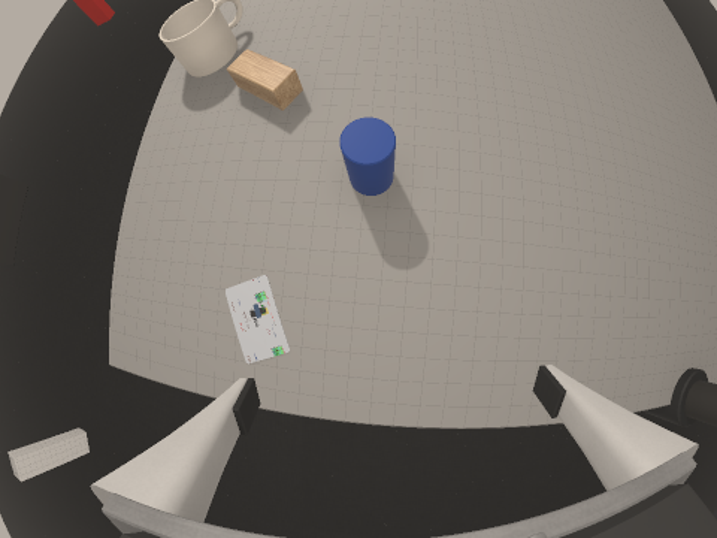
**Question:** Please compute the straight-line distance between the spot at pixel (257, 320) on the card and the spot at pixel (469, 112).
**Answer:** approx. 34.2 cm

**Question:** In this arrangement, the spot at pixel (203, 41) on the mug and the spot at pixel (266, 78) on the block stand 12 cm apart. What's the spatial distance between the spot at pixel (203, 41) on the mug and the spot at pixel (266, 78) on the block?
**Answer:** 12 cm

